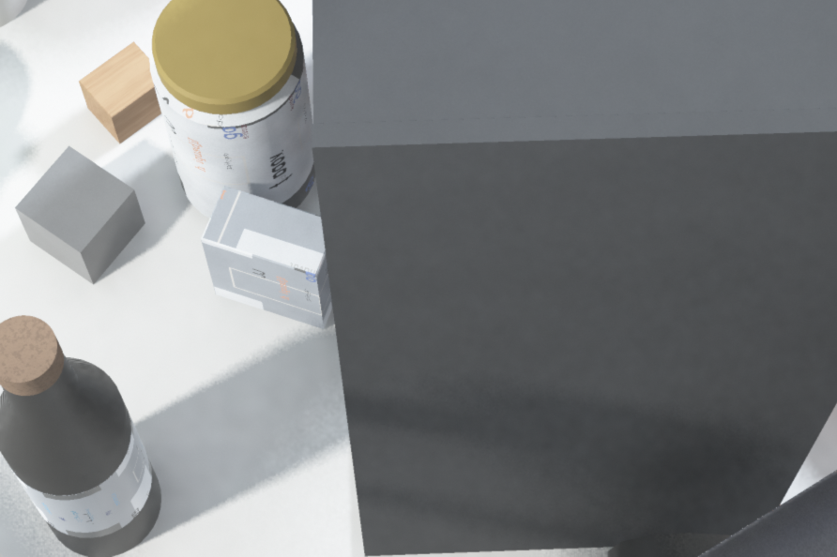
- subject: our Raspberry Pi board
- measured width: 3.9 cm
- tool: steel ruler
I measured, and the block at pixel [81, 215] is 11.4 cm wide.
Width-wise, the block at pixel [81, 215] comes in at 11.4 cm.
